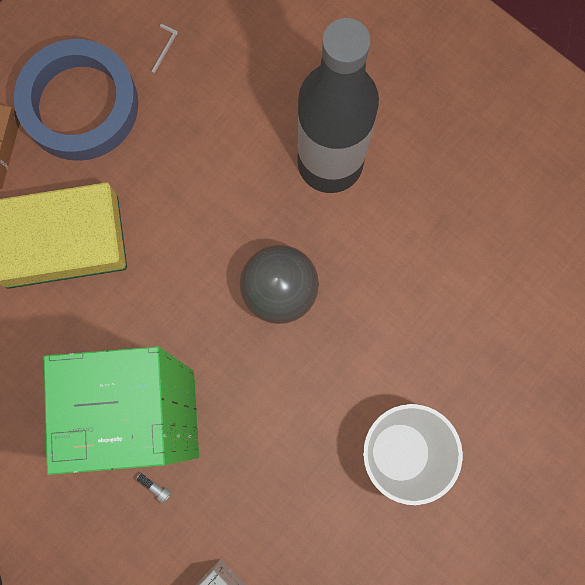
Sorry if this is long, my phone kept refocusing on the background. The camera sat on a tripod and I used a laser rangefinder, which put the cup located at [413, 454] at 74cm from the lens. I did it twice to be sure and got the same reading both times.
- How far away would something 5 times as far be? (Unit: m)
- 3.7 meters
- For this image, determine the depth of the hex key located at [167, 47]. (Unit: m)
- About 0.81 meters
